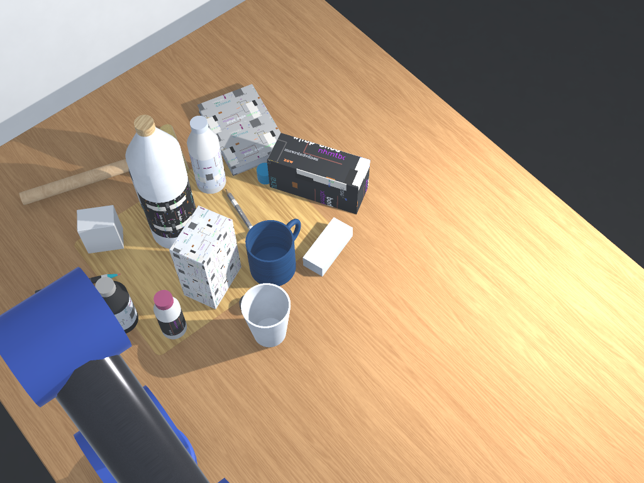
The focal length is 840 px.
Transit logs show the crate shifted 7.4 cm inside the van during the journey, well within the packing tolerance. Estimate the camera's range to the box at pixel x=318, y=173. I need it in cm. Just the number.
149.7
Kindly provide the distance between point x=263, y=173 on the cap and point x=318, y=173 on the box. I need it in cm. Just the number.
12.8
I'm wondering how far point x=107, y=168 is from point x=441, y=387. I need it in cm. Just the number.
73.6
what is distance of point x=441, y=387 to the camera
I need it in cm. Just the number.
138.8
